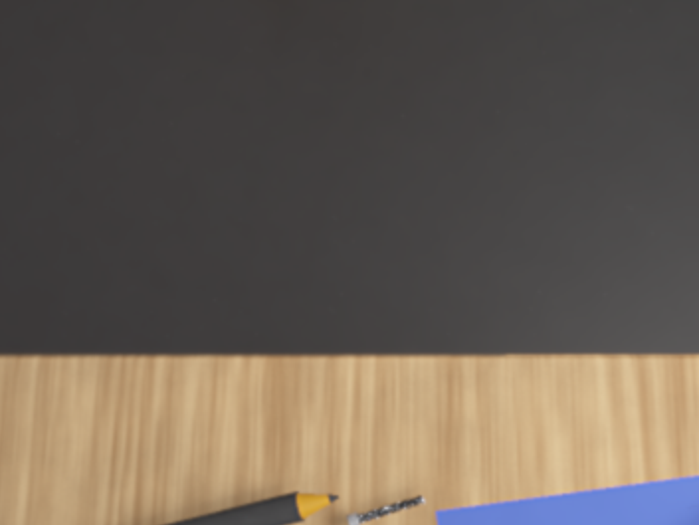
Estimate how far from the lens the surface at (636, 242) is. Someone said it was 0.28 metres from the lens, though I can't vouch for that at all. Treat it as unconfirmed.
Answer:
1.313 metres
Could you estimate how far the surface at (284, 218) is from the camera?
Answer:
1.406 metres
